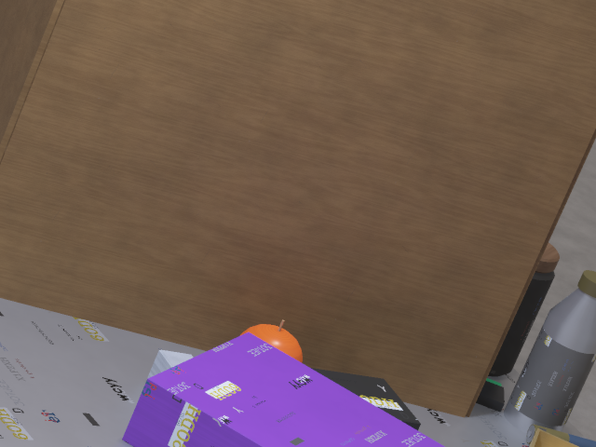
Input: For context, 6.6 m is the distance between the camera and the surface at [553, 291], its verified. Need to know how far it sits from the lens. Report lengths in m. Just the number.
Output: 6.6
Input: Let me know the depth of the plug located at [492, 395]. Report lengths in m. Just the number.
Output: 3.79
